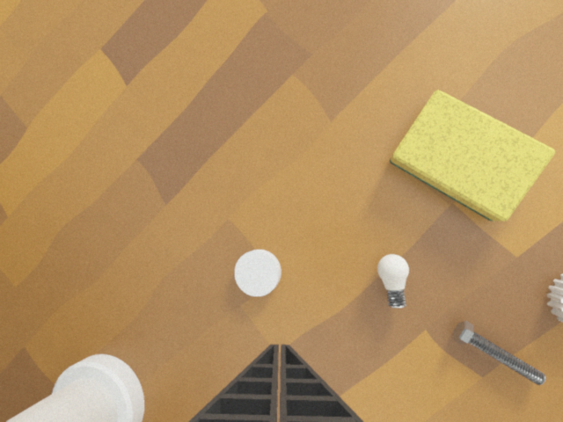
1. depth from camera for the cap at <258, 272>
27.5 cm
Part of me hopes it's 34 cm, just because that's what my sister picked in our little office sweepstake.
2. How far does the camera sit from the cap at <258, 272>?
27.5 cm
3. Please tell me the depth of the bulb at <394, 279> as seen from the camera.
24.3 cm
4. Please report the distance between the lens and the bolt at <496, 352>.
23.6 cm
